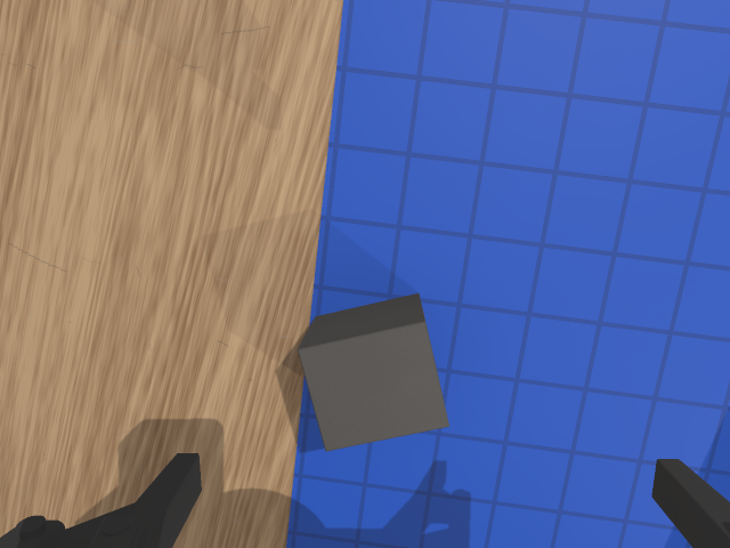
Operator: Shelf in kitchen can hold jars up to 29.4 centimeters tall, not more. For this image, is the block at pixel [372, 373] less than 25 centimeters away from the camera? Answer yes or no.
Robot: Yes
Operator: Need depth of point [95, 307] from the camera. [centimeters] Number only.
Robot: 23.5
